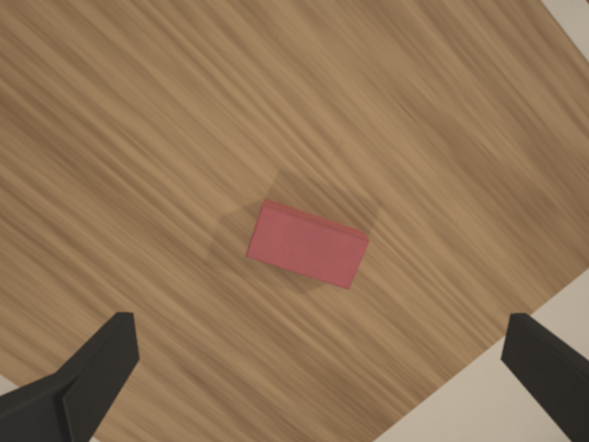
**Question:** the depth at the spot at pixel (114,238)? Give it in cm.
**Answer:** Somewhere near 22.8 centimeters.

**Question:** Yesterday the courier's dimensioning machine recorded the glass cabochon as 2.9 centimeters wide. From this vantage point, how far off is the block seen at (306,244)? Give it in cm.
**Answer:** Maybe 20.7 centimeters.

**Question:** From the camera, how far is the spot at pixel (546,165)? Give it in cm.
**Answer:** Estimated at 21.7 centimeters.

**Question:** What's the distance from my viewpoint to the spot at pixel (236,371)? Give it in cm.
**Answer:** About 25.4 centimeters from the camera.

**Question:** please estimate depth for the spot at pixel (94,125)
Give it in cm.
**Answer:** Approximately 21 centimeters.

